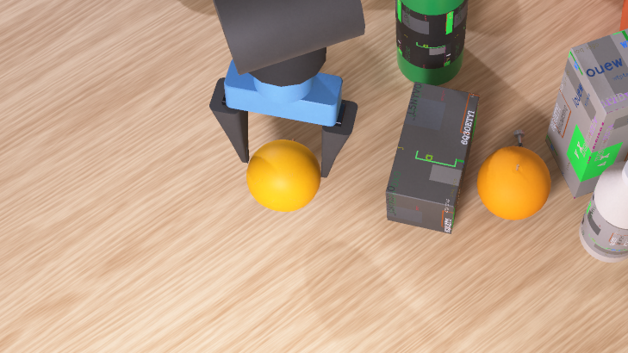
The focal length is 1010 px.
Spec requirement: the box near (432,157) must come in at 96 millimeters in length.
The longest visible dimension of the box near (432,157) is 147 millimeters.
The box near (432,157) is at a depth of 1015 millimeters.
